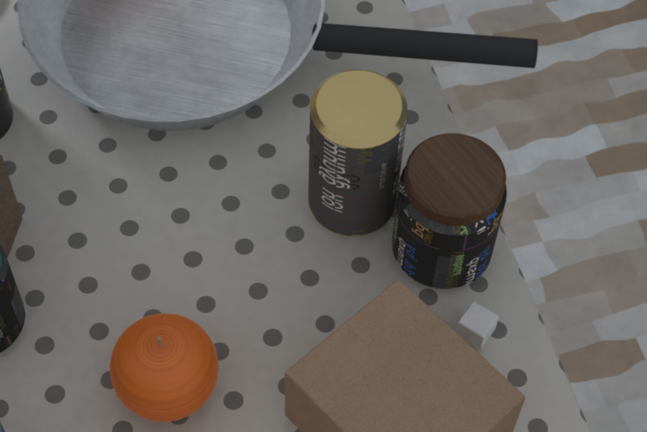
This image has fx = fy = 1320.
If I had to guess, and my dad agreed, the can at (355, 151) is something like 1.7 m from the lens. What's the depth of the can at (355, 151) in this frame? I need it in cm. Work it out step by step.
Physical size ≈ 6.4 cm
Opposite edges: (309, 152), (402, 153)
Apparent size = √((402 - 309)² + (153 - 152)²) = 93 px
Distance from the camera = focal length · physical size / apparent size = 1320 · 6.4 / 93 = 90.8 cm
